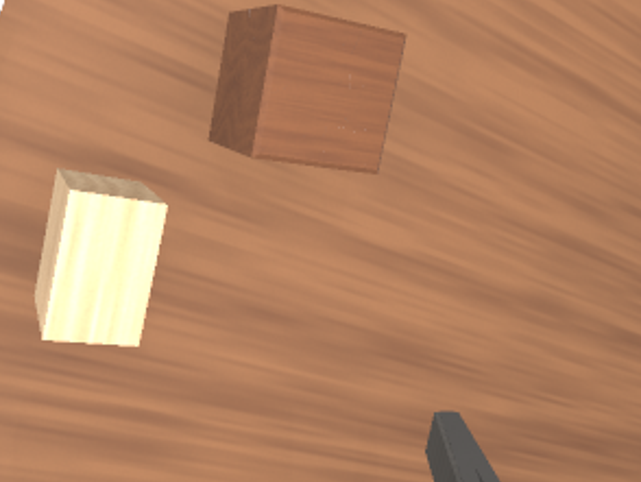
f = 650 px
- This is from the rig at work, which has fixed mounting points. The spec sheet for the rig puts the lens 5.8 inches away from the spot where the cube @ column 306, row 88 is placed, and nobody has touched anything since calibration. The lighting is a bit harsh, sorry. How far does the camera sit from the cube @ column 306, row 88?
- 5.8 inches
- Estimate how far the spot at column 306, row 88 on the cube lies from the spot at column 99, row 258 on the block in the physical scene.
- 2.4 inches
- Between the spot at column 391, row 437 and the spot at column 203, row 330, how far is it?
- 3.3 inches
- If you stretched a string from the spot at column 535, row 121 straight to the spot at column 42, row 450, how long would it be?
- 7.3 inches
